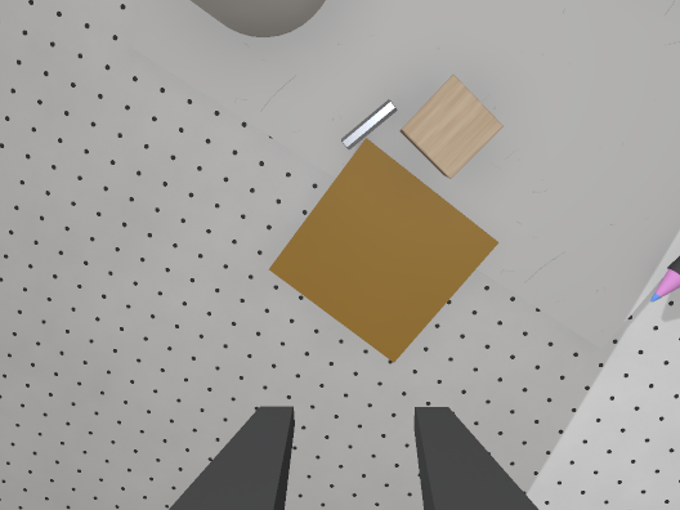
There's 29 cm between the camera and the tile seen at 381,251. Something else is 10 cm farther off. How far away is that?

Going by the figure you gave, it's 39 cm.

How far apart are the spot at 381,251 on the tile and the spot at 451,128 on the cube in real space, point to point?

I get 8.3 cm.

